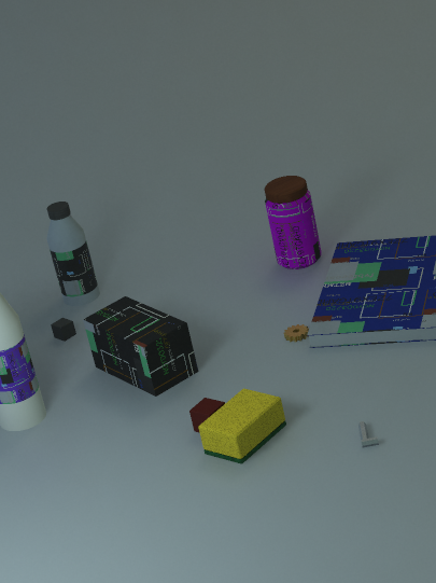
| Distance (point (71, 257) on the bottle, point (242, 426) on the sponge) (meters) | 0.5 |
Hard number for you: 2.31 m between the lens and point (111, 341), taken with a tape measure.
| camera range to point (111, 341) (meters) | 2.31 |
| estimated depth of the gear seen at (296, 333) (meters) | 2.34 |
